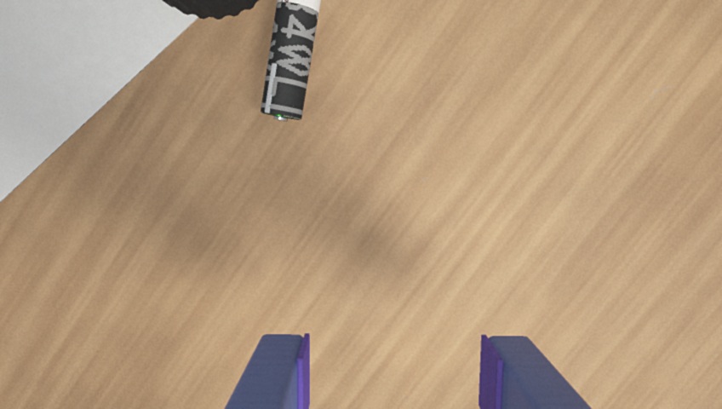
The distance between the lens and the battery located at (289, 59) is 15.7 cm.
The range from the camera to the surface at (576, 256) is 17.8 cm.
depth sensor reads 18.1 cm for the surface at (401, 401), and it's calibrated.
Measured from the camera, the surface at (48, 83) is 16.8 cm away.
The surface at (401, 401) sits 18.1 cm from the camera.
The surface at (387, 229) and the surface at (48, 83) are 13 cm apart.
